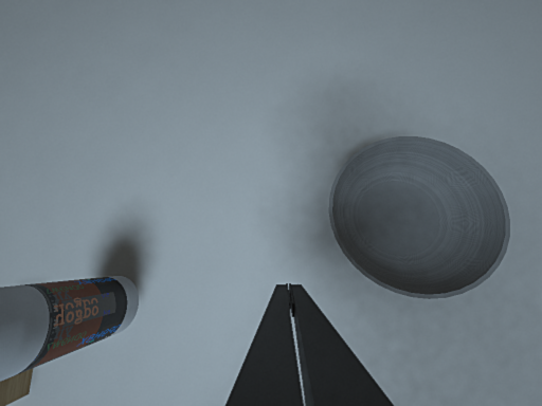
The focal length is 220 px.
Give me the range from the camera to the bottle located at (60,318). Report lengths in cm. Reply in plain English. Relative to the camera, the bottle located at (60,318) sits at a depth of 14.8cm.
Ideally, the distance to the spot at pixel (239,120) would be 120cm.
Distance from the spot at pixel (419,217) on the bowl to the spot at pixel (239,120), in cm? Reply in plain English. The spot at pixel (419,217) on the bowl and the spot at pixel (239,120) are 21.3cm apart.
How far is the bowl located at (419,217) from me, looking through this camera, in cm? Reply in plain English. The distance between the lens and the bowl located at (419,217) is 19.7cm.
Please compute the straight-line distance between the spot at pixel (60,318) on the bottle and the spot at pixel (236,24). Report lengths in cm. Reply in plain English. The segment joining the spot at pixel (60,318) on the bottle and the spot at pixel (236,24) has a length of 36.6cm.
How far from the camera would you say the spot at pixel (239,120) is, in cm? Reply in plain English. The camera is separated from the spot at pixel (239,120) by 25.5cm.
